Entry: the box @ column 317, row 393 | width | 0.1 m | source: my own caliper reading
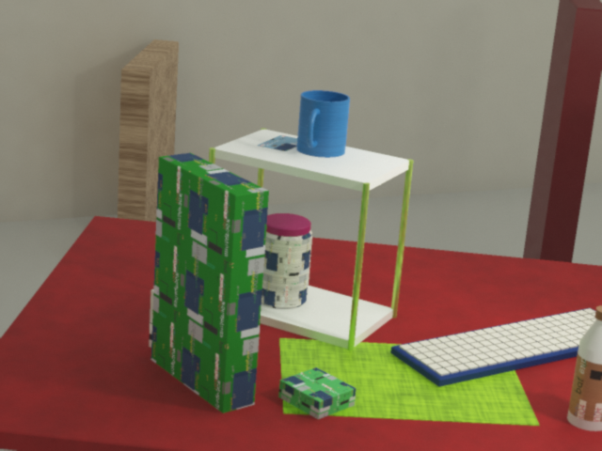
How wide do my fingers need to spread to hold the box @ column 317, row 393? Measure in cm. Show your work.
Actual size ≈ 10.0 cm (given)
So the width is 10.0 cm.
